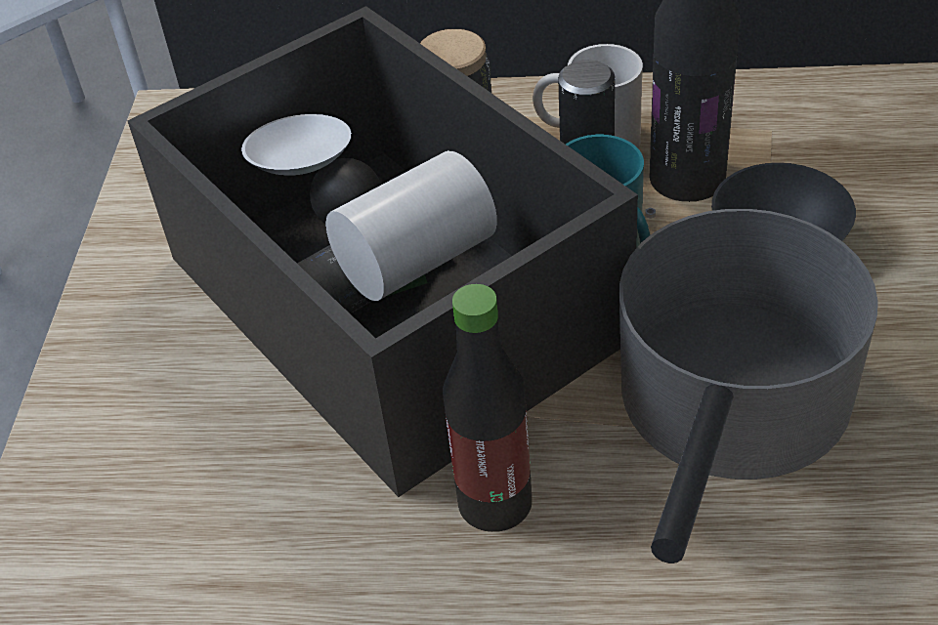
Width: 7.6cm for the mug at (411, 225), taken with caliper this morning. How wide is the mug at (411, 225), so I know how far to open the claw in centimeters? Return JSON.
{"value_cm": 7.6}
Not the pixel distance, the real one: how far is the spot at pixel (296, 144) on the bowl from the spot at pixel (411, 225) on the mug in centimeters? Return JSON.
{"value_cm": 25.9}
